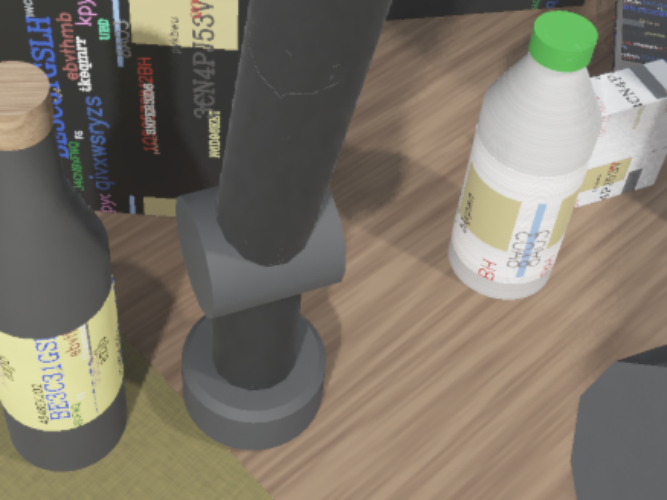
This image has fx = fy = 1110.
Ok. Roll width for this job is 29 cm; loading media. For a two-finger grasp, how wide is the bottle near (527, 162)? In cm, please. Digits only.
5.8
